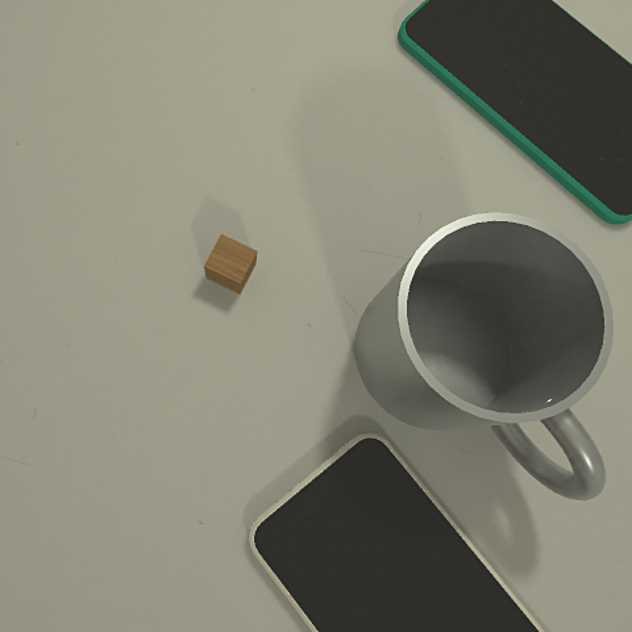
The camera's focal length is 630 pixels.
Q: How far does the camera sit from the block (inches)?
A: 10.7 inches
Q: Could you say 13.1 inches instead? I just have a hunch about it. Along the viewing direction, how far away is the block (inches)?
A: 10.7 inches
